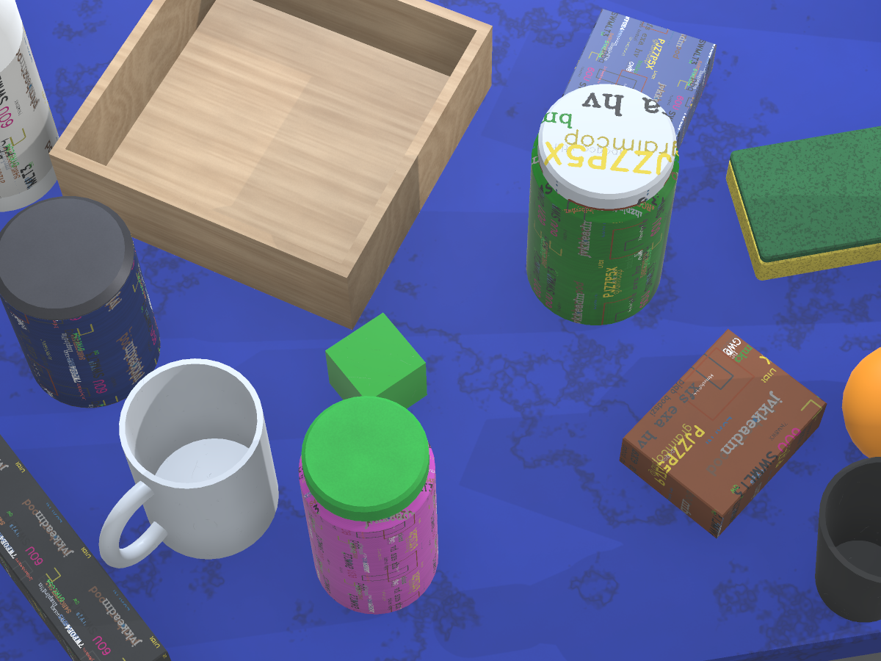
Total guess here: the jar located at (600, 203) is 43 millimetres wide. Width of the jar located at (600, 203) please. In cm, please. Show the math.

Depth ~ 105.7 cm
Edge pixels: (529, 201), (672, 208)
Apparent span = sqrt((672 - 529)**2 + (208 - 201)**2) = 143 px
Focal length ~ 2010 px
True span = depth * apparent span / focal length = 105.7 * 143 / 2010 = 7.5 cm
